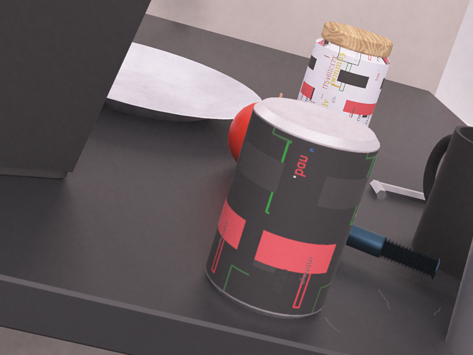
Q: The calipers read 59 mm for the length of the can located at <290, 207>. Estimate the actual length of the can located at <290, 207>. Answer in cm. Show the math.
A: Actual span = 5.9 cm (given)
No estimate is needed, so the answer is 5.9 cm.
